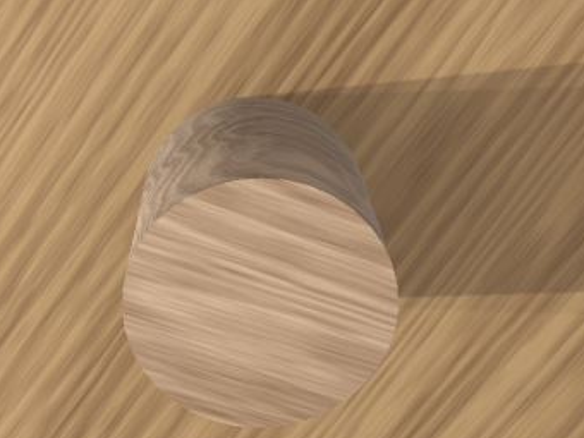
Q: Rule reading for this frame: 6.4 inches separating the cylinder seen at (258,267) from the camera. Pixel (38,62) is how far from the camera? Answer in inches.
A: 7.6 inches
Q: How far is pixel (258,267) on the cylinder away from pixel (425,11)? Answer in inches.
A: 2.4 inches
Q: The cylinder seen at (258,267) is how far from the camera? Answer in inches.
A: 6.4 inches
